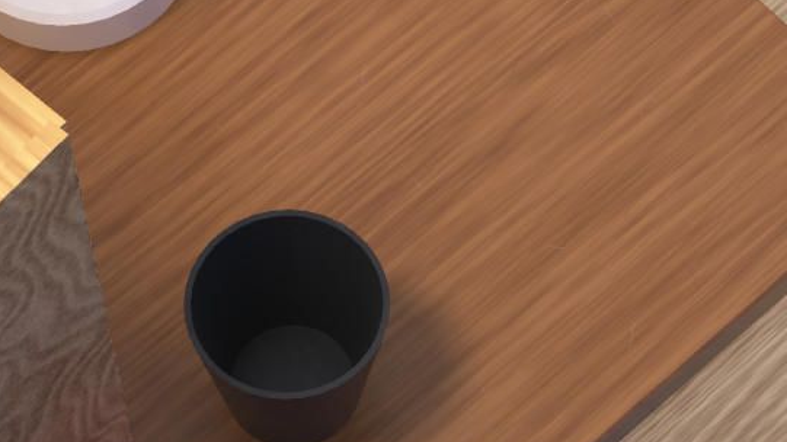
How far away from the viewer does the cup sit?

1.5 m

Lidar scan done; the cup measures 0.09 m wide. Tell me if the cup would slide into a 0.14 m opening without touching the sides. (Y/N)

Y

